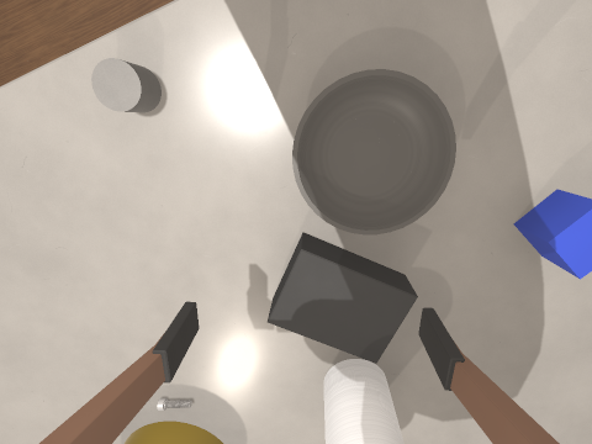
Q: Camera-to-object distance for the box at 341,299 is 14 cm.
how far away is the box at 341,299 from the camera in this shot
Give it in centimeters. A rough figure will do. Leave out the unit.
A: 14
